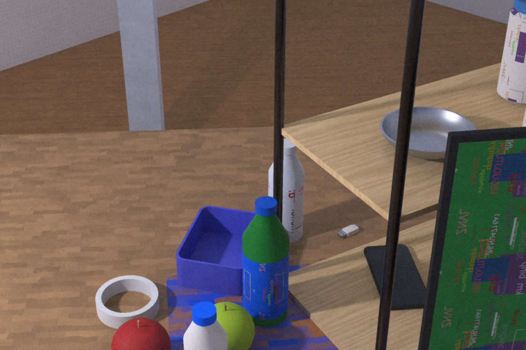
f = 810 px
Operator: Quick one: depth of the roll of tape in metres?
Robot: 1.235 m
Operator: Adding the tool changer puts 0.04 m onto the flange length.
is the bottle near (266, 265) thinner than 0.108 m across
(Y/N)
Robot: Y
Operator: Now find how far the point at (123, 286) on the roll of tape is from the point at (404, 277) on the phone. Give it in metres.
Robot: 0.428 m
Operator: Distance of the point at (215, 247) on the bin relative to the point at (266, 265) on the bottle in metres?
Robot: 0.229 m
